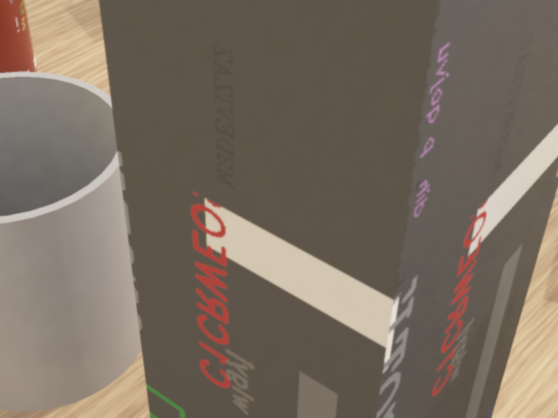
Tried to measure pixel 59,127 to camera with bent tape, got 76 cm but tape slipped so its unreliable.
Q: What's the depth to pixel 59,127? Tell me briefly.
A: Pixel 59,127 has a depth from the camera of 33.8 cm.
